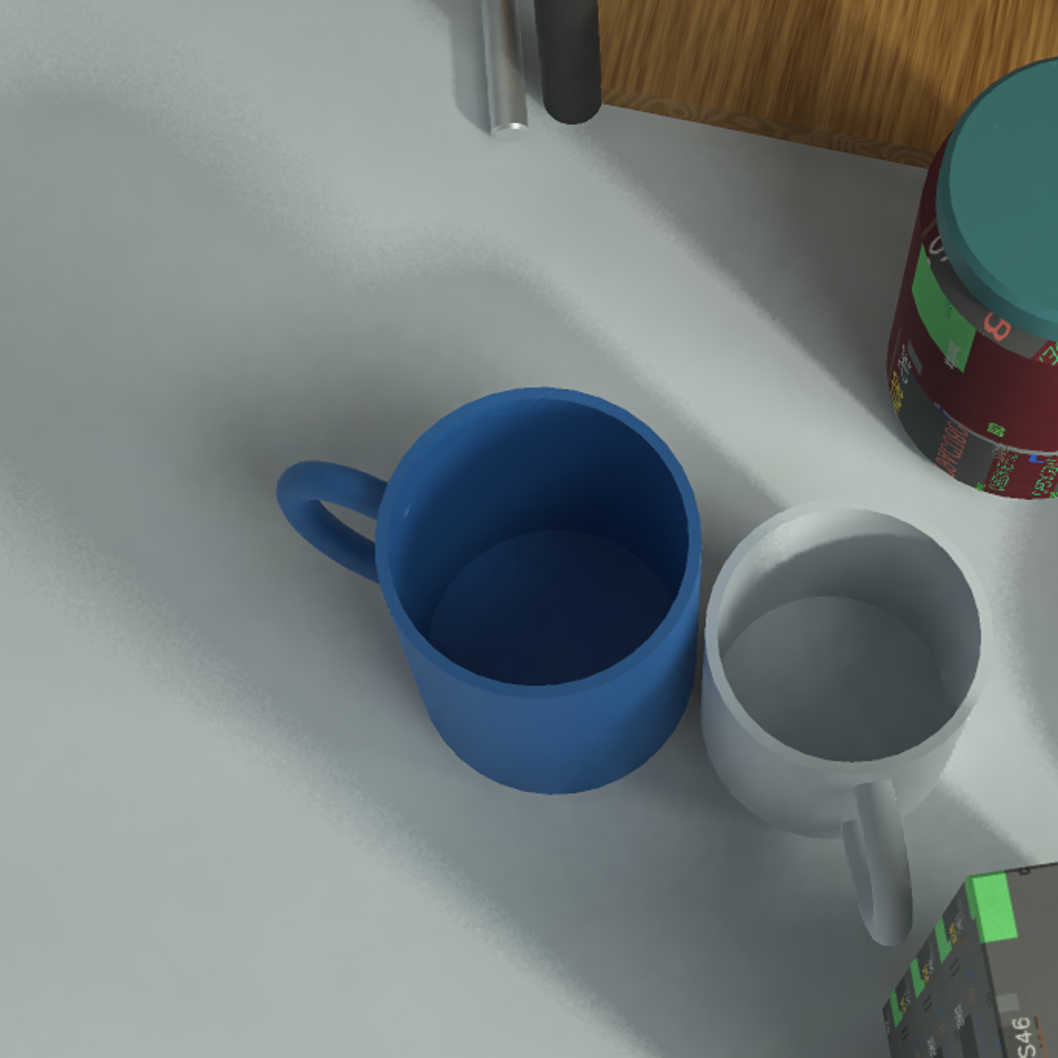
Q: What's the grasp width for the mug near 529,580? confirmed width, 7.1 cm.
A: You said it's 7.1 cm.
